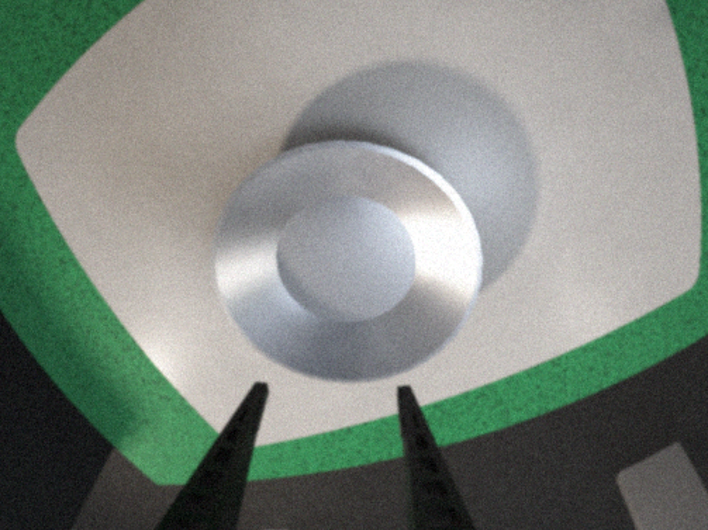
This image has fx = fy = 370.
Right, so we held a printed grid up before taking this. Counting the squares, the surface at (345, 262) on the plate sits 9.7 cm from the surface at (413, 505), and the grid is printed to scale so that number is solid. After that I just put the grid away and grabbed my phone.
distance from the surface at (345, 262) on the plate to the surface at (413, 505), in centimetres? 9.7 cm
